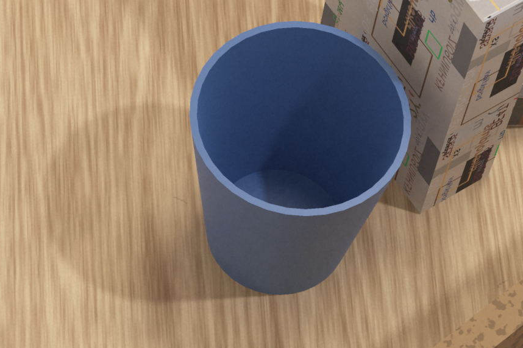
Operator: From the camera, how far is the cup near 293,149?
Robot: 1021 millimeters
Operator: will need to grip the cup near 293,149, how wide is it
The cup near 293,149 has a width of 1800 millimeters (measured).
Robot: About 86 millimeters, going by the photo. Is 1800 millimeters a typo?
